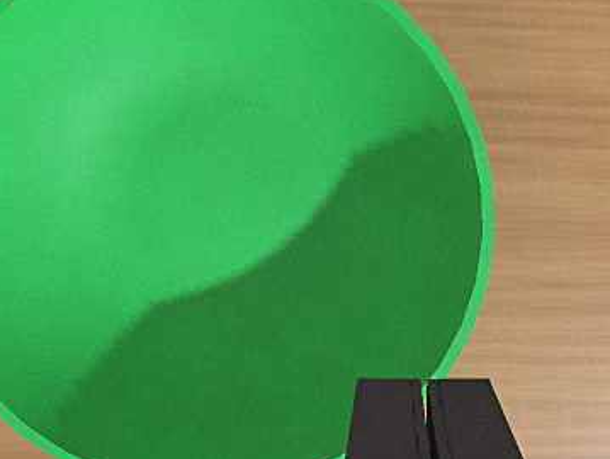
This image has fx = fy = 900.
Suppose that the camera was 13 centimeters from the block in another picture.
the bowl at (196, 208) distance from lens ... 25.5 centimeters
